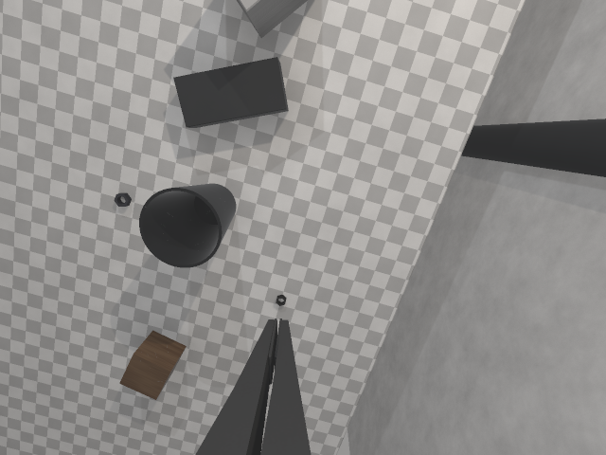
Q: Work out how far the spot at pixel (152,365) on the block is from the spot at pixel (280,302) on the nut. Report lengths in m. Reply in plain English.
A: approx 0.181 m
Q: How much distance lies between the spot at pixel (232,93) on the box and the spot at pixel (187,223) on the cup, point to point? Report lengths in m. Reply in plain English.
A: Roughly 0.156 m in a straight line.
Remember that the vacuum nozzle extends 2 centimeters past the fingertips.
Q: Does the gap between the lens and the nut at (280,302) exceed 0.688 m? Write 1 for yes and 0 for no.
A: 0
